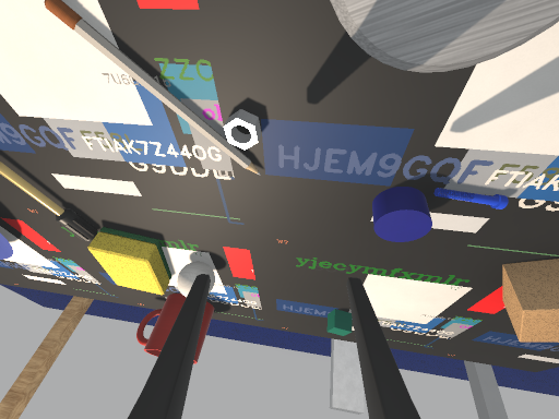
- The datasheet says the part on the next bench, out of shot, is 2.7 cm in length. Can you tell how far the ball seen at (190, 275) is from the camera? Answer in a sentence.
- That's 28.9 cm.
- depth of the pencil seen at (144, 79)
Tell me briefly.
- 14.2 cm, roughly.
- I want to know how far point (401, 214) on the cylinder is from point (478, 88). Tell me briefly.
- Estimated: 7.7 cm.
